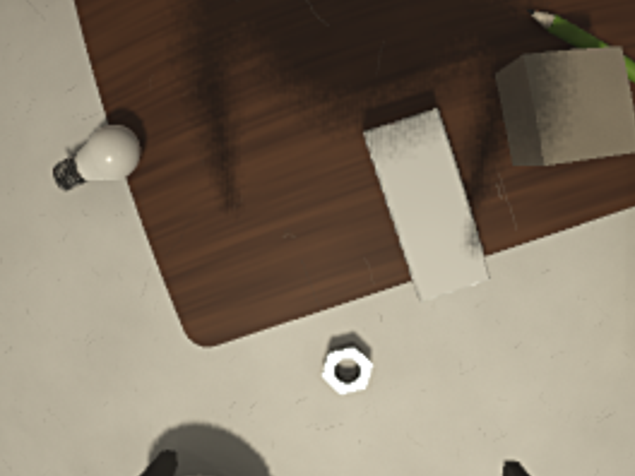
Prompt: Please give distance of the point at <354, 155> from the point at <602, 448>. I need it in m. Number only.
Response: 0.195

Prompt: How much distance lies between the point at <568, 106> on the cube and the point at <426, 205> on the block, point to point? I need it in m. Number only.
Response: 0.067

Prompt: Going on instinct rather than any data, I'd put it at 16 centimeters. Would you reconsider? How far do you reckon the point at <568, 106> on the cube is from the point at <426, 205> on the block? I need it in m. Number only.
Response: 0.067

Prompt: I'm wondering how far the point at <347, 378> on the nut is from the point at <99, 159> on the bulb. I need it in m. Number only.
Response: 0.144

